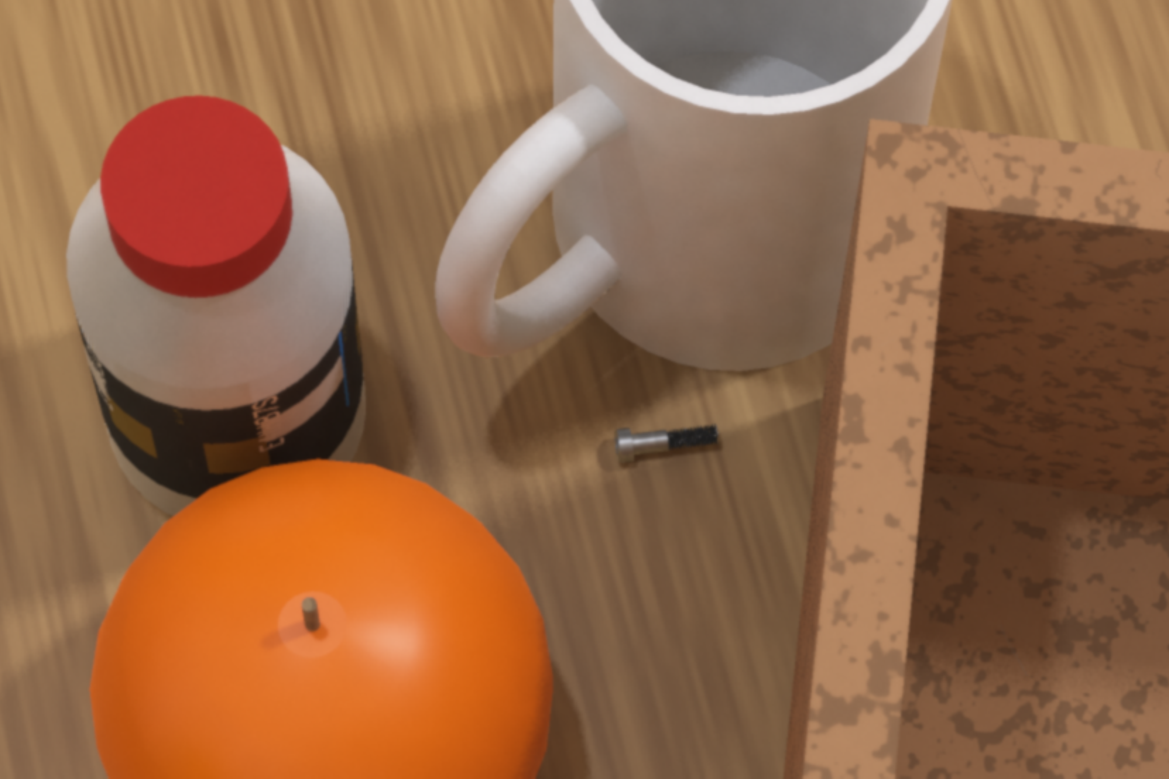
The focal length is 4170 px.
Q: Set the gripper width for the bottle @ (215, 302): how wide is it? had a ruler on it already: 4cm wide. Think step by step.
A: Real span ~ 4.0 cm (as stated)
Answer: 4.0 cm
